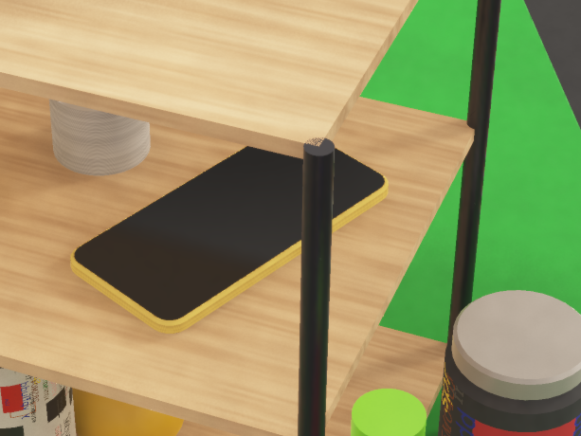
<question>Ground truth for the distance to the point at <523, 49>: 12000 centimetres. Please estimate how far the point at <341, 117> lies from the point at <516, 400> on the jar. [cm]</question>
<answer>28 centimetres</answer>
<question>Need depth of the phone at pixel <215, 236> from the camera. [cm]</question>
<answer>92.6 centimetres</answer>
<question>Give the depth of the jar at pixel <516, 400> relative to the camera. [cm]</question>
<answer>97.4 centimetres</answer>
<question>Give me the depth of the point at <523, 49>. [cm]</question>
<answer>I think there's been a mix-up: it looks like 137.8 centimetres, not 12000 centimetres.</answer>
